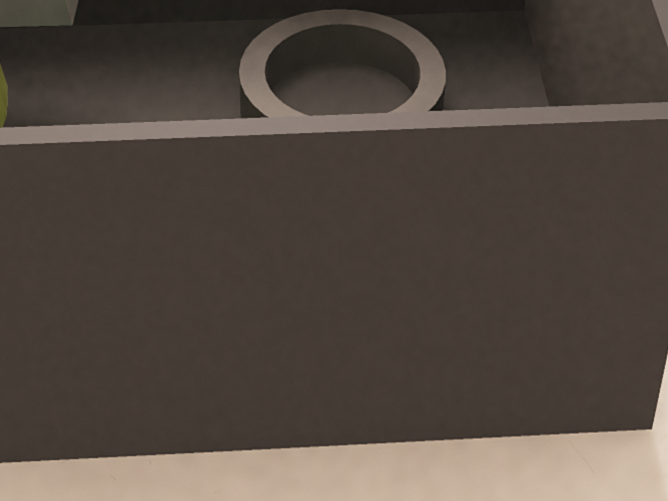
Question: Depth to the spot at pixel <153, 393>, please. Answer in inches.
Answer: 29.4

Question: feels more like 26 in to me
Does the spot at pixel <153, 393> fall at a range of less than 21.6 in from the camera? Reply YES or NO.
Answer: NO

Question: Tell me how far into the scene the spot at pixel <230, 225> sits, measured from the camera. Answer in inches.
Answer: 27

